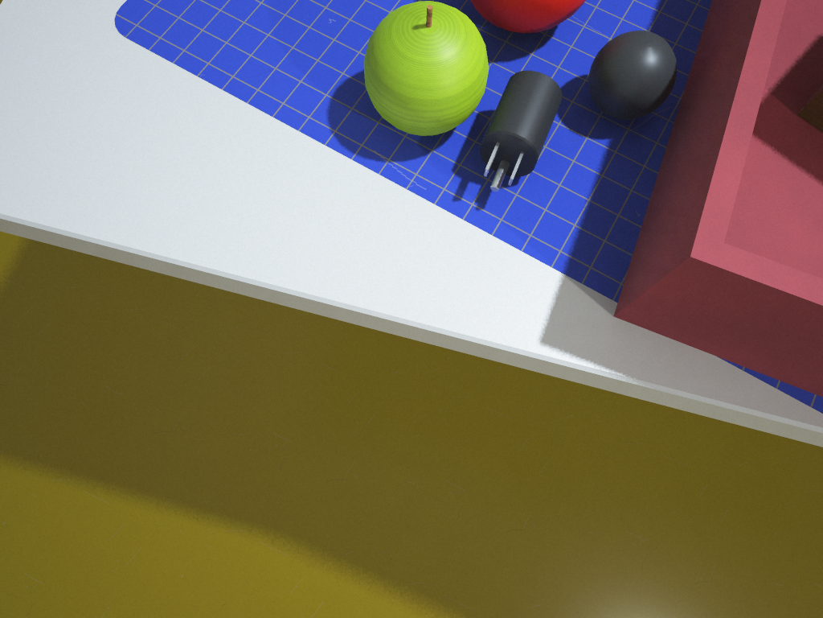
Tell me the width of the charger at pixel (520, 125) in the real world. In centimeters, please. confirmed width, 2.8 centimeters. 2.8 centimeters
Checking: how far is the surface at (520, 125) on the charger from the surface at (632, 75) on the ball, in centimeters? 6.3 centimeters
